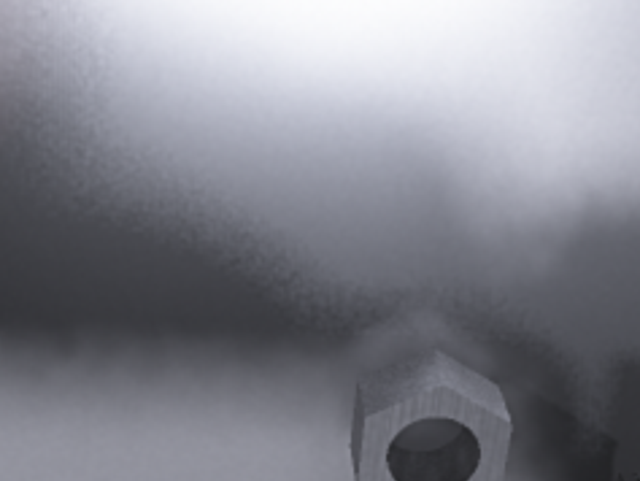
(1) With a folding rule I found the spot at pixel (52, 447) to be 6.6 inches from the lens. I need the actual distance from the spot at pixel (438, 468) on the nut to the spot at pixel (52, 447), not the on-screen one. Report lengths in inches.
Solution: Straight line: 2 inches.
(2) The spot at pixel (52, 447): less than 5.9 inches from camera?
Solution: no
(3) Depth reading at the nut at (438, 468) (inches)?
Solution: That's 6.6 inches.
